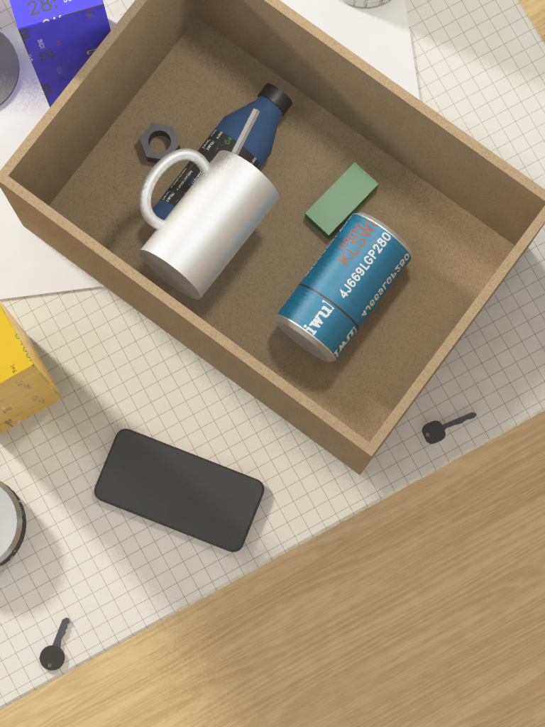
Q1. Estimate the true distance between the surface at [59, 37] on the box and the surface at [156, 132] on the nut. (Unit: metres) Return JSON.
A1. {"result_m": 0.17}

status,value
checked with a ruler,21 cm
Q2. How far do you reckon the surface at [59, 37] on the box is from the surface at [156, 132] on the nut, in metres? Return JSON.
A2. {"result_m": 0.21}

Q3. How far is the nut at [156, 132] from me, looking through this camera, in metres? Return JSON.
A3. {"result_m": 1.93}

